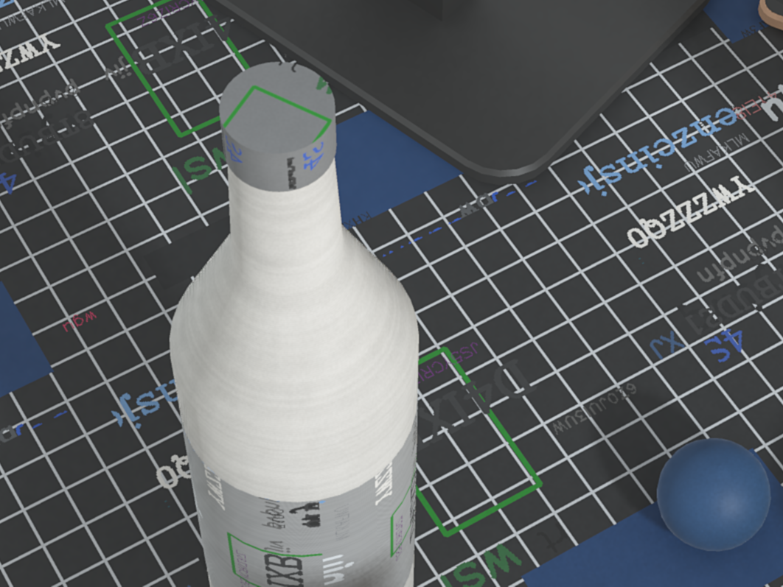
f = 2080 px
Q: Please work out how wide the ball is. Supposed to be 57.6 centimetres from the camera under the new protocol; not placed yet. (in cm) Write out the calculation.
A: Distance ≈ 78.1 cm
Edge pixels: (657, 494), (770, 494)
Apparent span = 770 - 657 = 113 px
True span = distance × apparent span / focal length = 78.1 × 113 / 2080 = 4.2 cm
